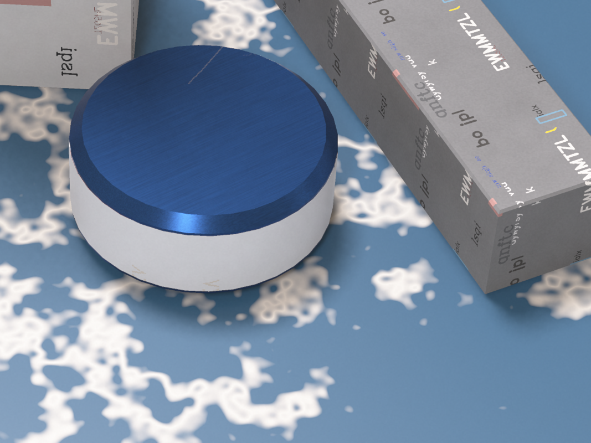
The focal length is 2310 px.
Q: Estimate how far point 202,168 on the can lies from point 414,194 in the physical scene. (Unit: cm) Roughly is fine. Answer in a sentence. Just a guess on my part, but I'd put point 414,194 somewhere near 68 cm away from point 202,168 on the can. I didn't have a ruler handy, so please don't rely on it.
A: The distance is about 8 cm.
